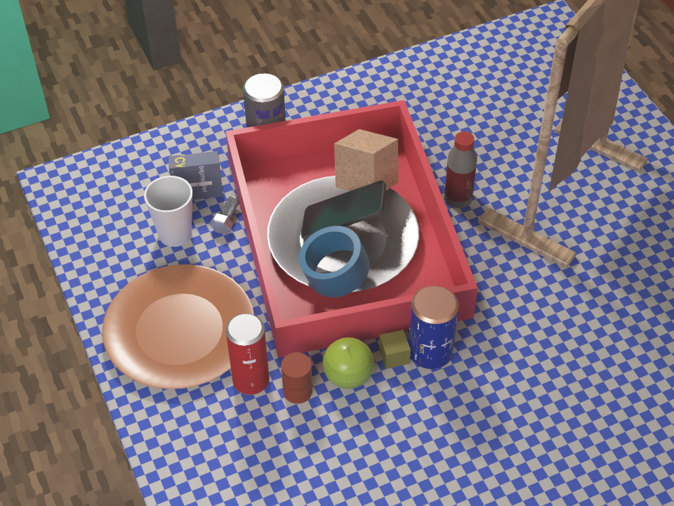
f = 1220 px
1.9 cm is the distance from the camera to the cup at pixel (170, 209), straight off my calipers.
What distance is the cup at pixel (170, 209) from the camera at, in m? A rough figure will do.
I think there's been a mix-up: it looks like 1.9m, not 1.9 cm.
